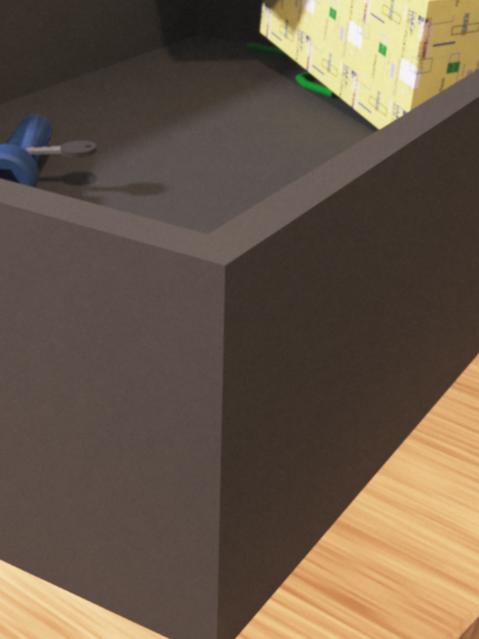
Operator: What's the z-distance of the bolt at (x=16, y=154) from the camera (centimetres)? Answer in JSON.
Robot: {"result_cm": 57.4}
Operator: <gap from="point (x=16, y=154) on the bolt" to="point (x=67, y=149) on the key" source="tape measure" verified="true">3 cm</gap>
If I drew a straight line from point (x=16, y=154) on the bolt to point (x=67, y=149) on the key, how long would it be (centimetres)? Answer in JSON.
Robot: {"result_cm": 3}
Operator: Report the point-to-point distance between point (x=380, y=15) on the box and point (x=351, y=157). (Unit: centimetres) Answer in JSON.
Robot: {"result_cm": 36.5}
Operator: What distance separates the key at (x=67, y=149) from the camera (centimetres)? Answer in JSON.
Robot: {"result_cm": 56.7}
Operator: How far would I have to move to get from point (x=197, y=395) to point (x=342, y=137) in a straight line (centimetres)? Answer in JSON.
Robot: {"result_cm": 43.4}
